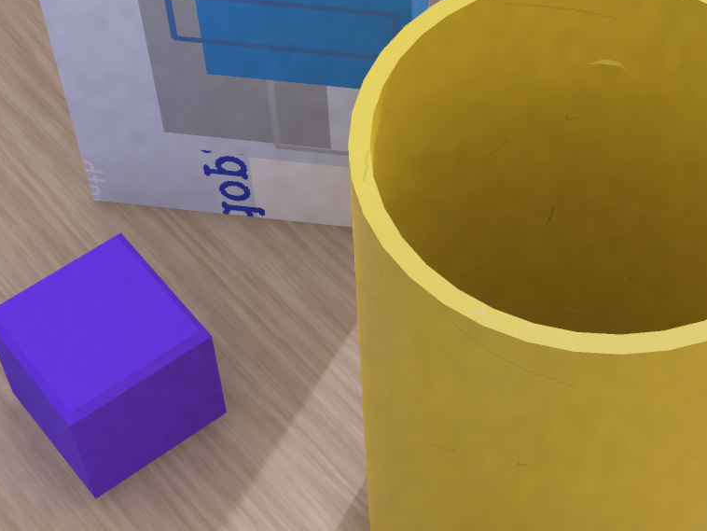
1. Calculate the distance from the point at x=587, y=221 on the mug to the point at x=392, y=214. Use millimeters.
48
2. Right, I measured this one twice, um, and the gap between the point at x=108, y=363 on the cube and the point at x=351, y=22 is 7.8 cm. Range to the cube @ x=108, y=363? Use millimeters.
302
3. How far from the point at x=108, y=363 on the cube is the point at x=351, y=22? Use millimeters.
78
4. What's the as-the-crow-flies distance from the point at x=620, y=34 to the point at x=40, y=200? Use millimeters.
160
